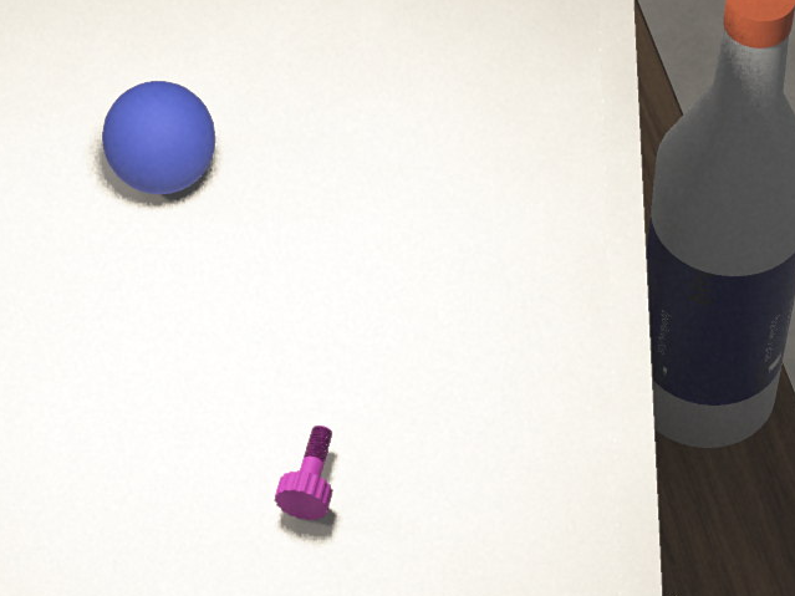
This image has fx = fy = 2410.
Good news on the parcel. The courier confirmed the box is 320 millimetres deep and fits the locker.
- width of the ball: 42 millimetres
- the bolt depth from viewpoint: 827 millimetres
